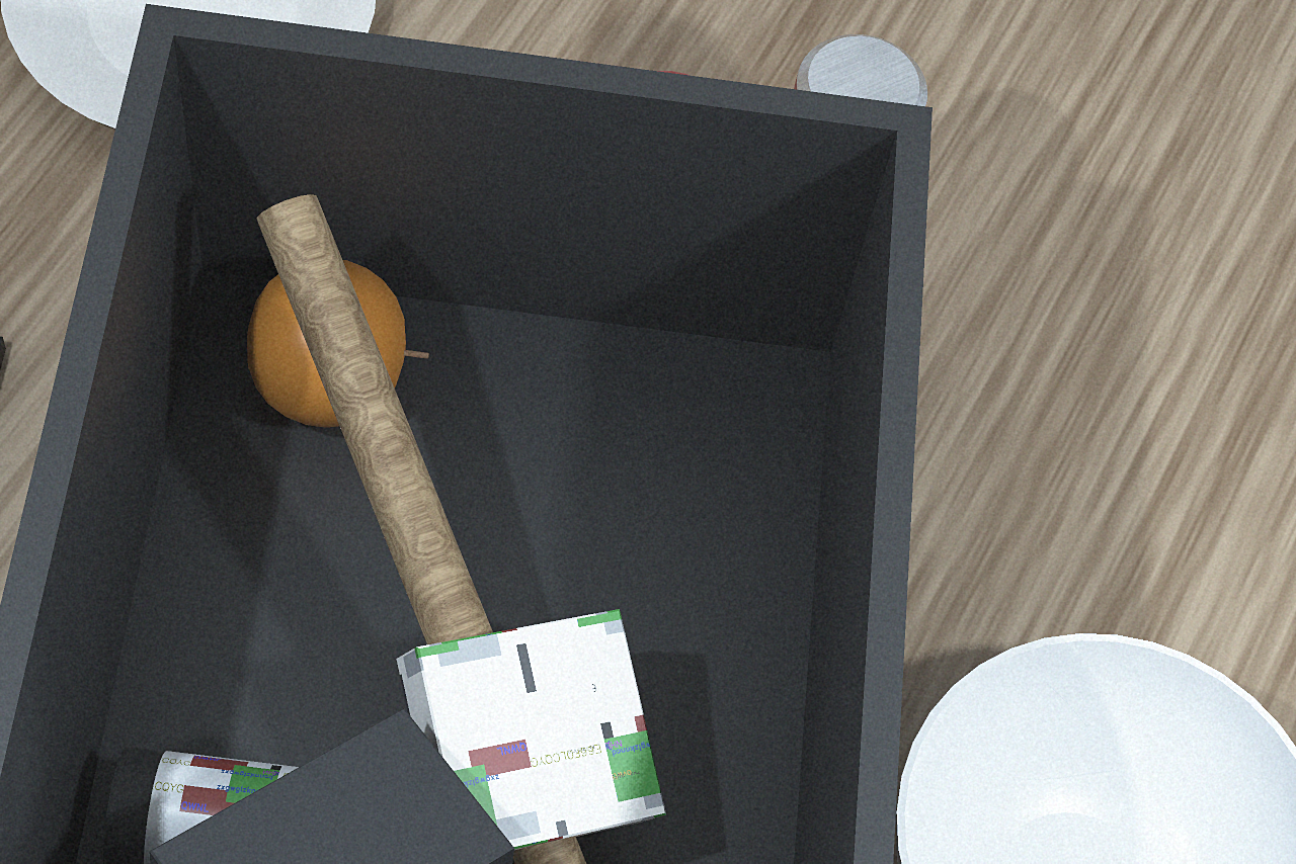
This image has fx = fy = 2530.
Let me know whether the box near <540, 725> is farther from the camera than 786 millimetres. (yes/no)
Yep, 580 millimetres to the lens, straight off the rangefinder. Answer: No.
